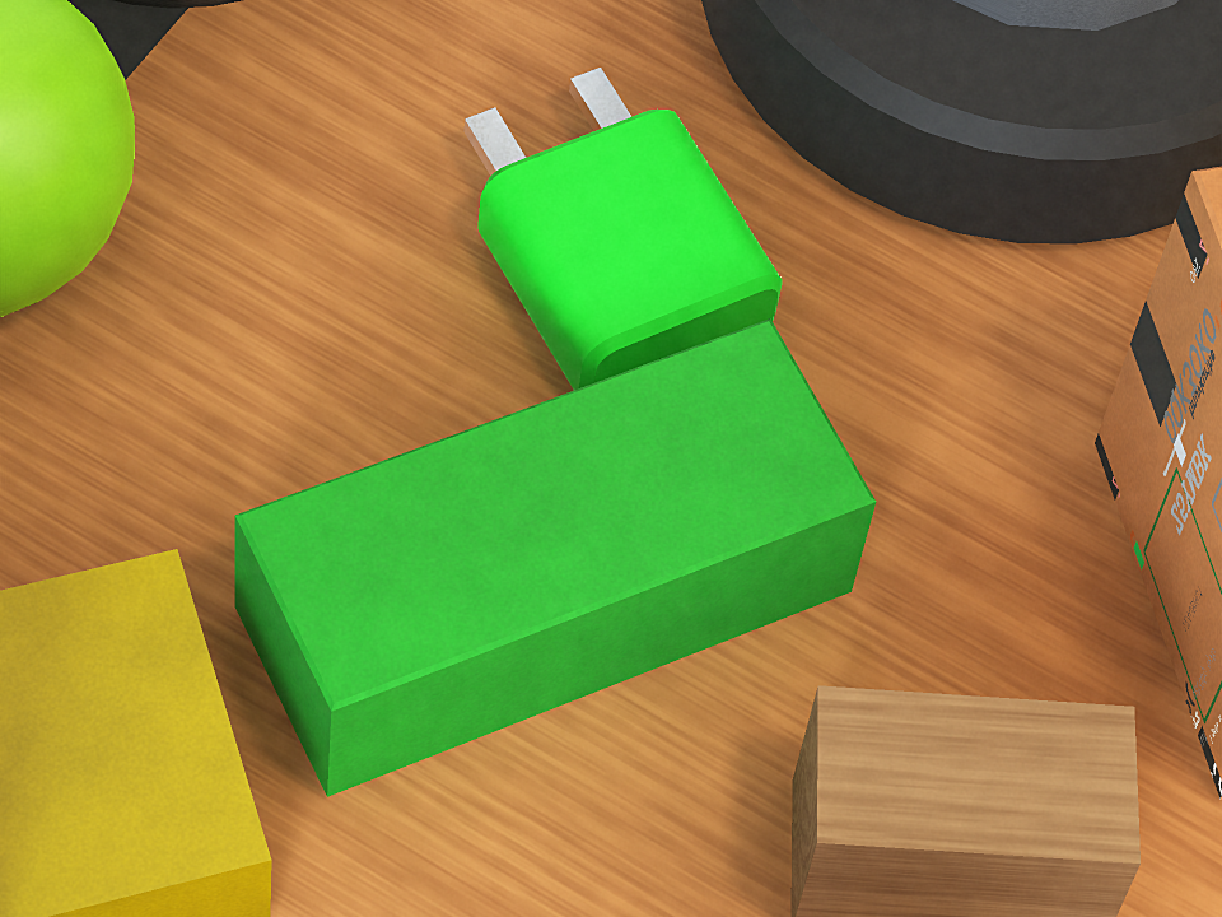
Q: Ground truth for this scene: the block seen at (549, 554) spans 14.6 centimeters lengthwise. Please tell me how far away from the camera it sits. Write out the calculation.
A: True size ≈ 14.6 cm, as given
Edges: (262, 663), (838, 437)
Size in pixels = √((838 - 262)² + (663 - 437)²) = 619 px
Focal length ≈ 4040 px
Distance from the camera = focal length × true size / size in pixels = 4040 × 14.6 / 619 = 95.3 cm
